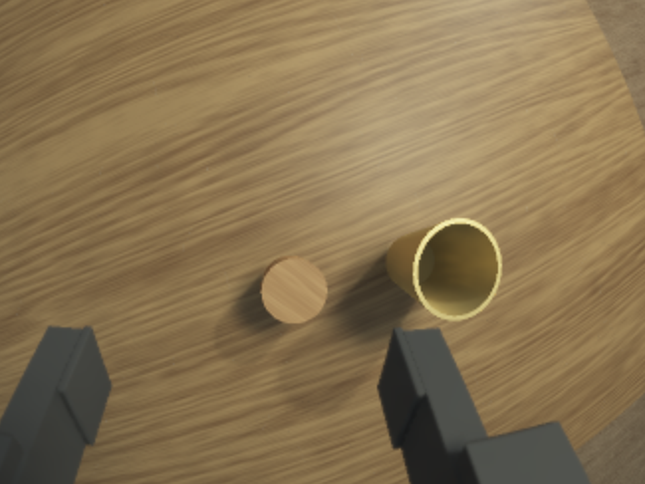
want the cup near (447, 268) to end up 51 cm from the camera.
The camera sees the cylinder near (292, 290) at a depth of 30 cm.
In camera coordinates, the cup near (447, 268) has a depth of 33 cm.
